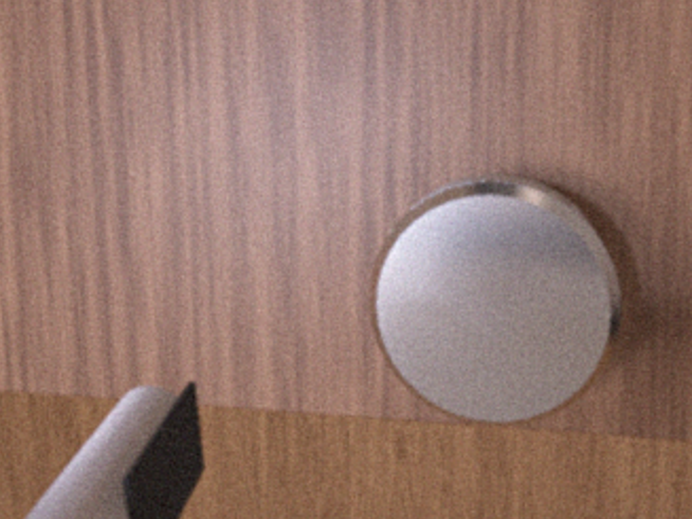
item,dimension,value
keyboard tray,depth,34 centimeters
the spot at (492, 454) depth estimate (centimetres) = 90.8
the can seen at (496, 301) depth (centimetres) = 19.1
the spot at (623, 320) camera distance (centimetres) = 21.4
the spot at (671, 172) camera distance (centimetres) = 19.6
